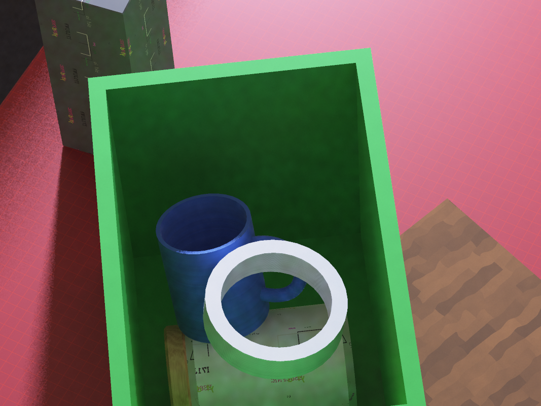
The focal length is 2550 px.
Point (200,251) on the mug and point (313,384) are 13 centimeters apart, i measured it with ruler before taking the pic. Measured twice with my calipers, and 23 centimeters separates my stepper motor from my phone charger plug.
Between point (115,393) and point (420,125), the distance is 47 centimeters.
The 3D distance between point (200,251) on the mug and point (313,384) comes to 13 centimeters.
